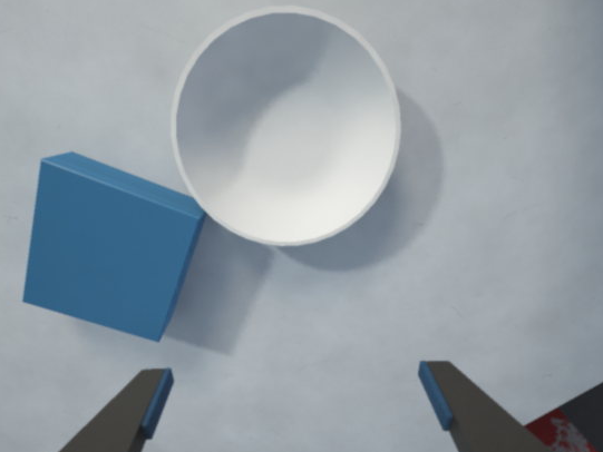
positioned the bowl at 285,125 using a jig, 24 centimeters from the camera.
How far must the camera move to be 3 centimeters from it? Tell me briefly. That would be 21 centimeters.
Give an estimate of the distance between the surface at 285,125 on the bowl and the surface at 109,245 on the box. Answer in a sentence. The straight-line distance between the surface at 285,125 on the bowl and the surface at 109,245 on the box is 15.5 centimeters.
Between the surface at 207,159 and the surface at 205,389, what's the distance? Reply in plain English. Straight-line distance, the surface at 207,159 to the surface at 205,389: 24 centimeters.
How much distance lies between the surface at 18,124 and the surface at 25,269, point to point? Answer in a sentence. A string stretched from the surface at 18,124 to the surface at 25,269 would measure 12.4 centimeters.
